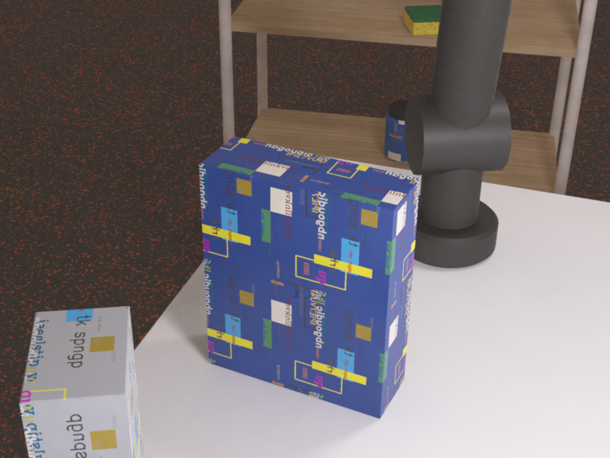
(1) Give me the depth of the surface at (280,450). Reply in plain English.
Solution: I'd say 31 inches.
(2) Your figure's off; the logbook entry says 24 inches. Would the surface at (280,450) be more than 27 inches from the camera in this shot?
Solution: No
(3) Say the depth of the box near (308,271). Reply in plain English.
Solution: The camera is 24 inches from the box near (308,271).
